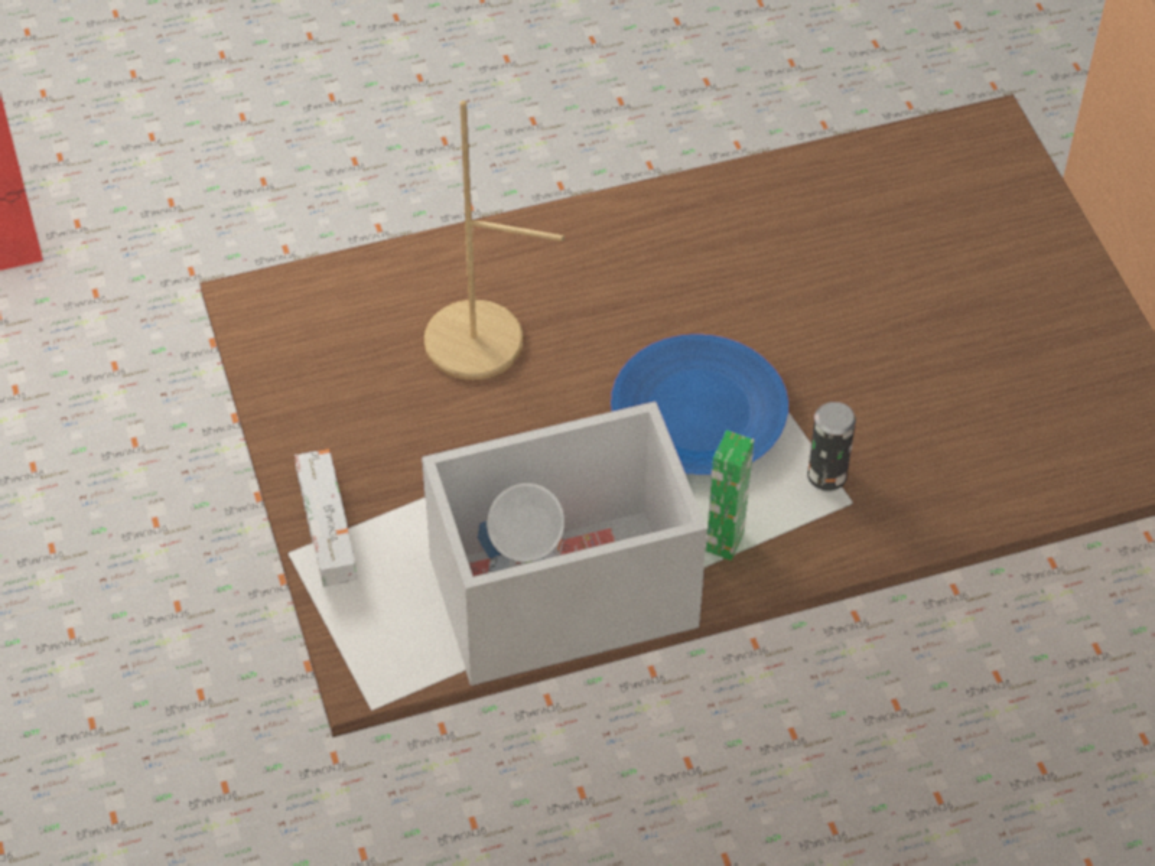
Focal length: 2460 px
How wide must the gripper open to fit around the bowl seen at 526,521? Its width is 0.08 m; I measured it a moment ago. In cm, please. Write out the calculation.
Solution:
Physical span = 8.0 cm (as stated)
No estimate is needed, so the answer is 8.0 cm.
